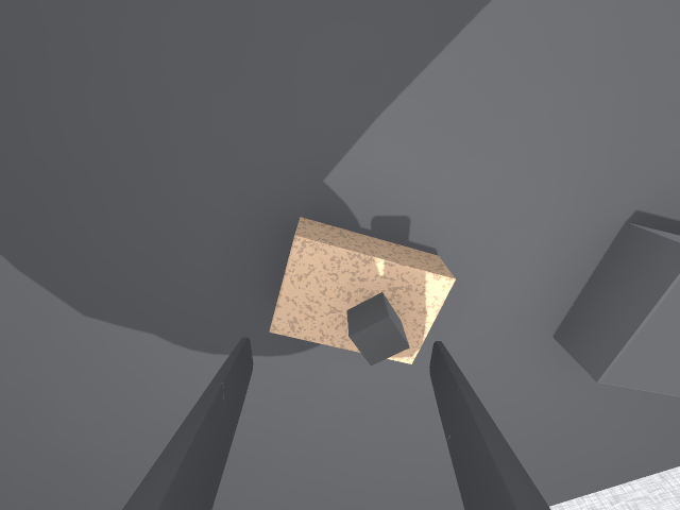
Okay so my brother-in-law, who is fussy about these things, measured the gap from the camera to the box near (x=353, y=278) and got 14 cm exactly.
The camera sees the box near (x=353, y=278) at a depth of 14 cm.
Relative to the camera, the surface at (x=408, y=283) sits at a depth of 14 cm.
